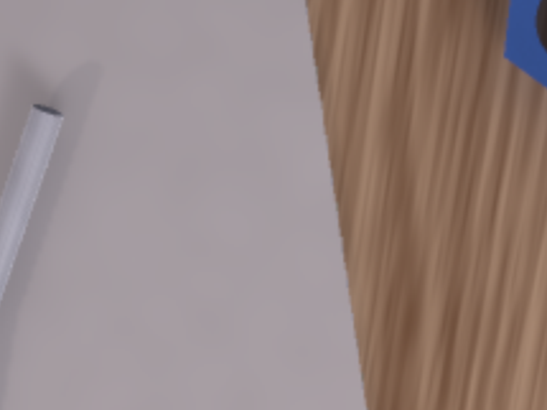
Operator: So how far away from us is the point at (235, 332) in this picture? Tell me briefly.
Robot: That's 0.216 m.
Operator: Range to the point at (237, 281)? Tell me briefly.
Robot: The camera is 0.215 m from the point at (237, 281).
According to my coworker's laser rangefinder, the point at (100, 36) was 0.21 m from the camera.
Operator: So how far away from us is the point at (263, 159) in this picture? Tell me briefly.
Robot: That's 0.207 m.
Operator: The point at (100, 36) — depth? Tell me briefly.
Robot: According to the information above, 0.21 m.
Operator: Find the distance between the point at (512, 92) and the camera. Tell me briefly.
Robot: The camera is 0.196 m from the point at (512, 92).
